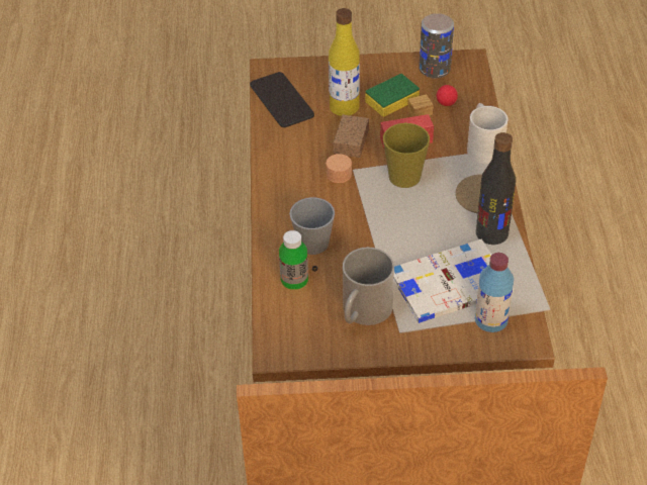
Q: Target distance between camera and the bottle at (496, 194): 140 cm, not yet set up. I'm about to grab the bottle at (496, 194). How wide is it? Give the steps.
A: Distance ≈ 210.0 cm
Edge pixels: (480, 186), (513, 190)
Size in pixels = √((513 − 480)² + (190 − 186)²) = 33 px
Focal length ≈ 1210 px
Real size = distance × size in pixels ÷ focal length = 210.0 × 33 ÷ 1210 = 5.7 cm
